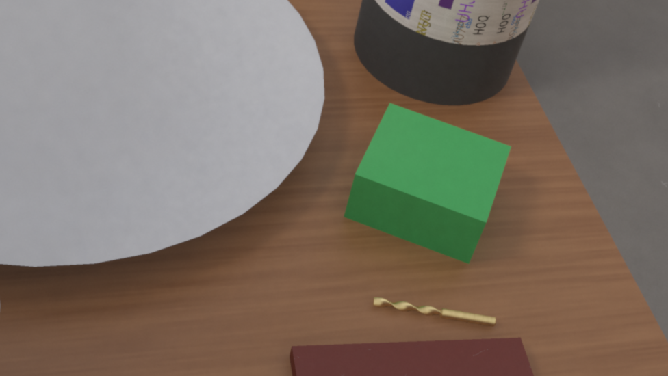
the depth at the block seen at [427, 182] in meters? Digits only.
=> 0.44
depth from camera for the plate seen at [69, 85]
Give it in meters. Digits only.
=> 0.48
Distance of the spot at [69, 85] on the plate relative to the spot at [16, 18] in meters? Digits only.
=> 0.06
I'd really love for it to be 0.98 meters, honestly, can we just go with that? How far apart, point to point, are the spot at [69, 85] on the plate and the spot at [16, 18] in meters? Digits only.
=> 0.06
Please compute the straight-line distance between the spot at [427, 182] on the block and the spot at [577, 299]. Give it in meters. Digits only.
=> 0.08
